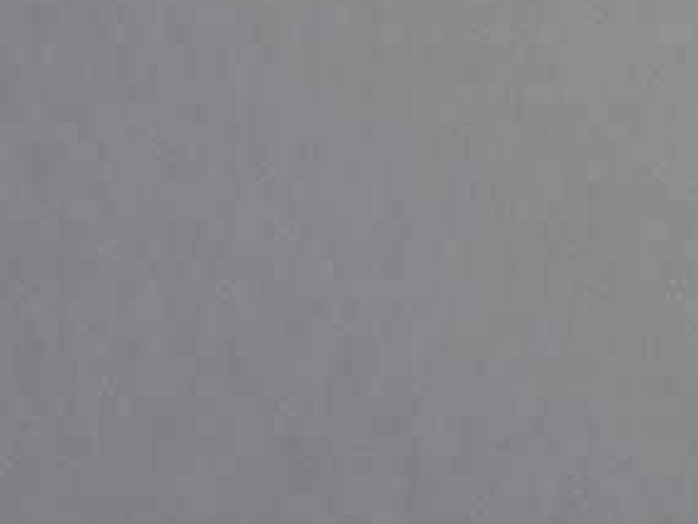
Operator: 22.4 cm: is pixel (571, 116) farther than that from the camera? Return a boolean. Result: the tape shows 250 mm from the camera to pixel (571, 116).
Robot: true
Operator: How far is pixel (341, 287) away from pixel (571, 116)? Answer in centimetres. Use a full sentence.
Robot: In the real scene, pixel (341, 287) and pixel (571, 116) are separated by 3.9 cm, point to point.
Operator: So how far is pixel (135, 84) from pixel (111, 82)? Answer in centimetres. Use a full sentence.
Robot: In the real scene, pixel (135, 84) and pixel (111, 82) are separated by 0.3 cm, point to point.
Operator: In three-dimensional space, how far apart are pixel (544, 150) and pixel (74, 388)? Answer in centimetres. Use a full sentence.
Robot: Taking depth into account, pixel (544, 150) and pixel (74, 388) are 7.4 cm apart.
